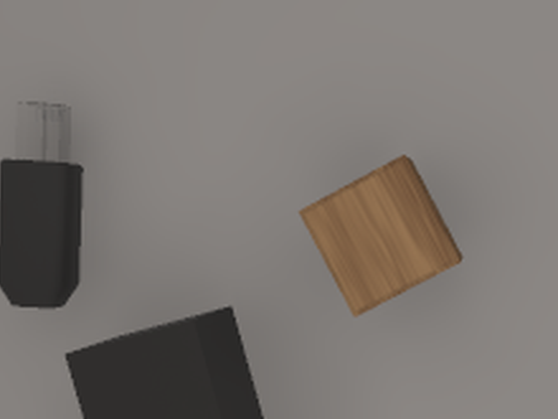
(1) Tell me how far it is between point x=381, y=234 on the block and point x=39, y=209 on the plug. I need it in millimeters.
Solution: 91 millimeters
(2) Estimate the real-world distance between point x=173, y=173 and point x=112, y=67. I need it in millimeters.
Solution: 33 millimeters
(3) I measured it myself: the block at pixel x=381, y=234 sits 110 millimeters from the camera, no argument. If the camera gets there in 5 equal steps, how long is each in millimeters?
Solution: 22 millimeters
